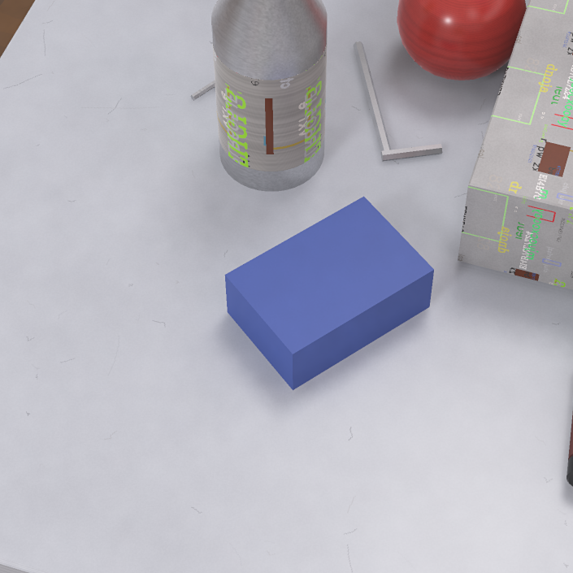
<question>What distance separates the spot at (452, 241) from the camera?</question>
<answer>Depth: 0.707 metres.</answer>
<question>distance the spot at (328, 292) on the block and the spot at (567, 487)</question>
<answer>My estimate is 0.131 metres.</answer>
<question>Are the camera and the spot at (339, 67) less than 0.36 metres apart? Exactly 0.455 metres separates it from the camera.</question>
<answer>No.</answer>
